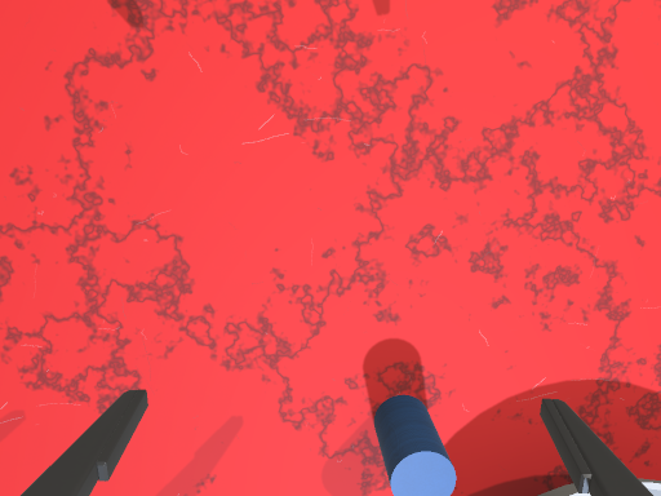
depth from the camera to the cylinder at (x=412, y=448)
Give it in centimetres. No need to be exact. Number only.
24
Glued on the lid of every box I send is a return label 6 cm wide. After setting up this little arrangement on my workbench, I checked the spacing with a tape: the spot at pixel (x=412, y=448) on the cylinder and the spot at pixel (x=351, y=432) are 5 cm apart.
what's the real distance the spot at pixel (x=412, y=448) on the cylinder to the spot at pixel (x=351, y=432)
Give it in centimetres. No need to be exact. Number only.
5
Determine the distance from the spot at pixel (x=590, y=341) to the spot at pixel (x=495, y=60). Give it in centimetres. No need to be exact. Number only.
13
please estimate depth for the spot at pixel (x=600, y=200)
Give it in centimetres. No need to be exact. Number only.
26
